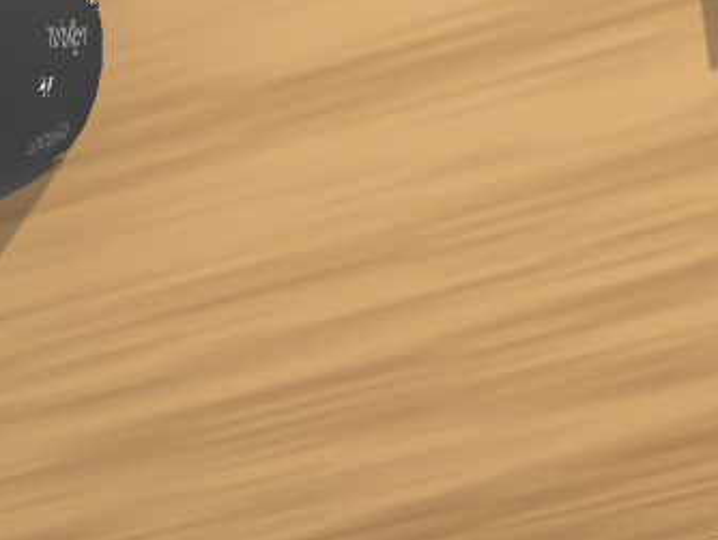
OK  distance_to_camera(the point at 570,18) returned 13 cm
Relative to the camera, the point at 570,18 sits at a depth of 13 cm.
